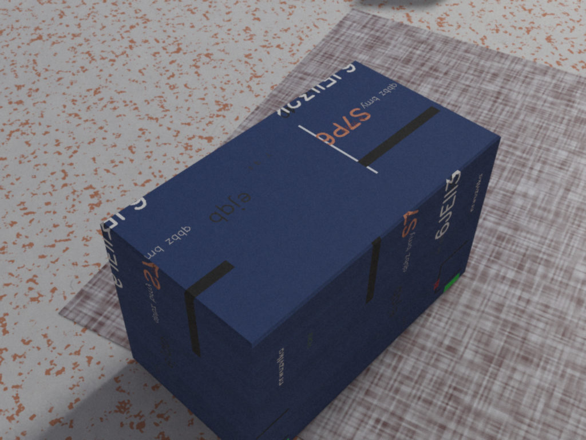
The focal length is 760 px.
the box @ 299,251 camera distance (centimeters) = 22.5
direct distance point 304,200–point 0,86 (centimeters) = 23.6
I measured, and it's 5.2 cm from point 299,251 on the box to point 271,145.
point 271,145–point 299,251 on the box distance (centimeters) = 5.2
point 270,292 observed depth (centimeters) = 23
